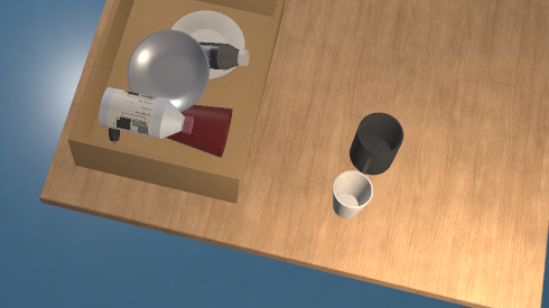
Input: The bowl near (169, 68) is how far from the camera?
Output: ~1.72 metres
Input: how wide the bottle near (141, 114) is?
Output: ~0.07 metres
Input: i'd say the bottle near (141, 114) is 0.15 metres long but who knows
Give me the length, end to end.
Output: ~0.16 metres
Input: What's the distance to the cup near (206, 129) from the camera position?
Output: ~1.68 metres
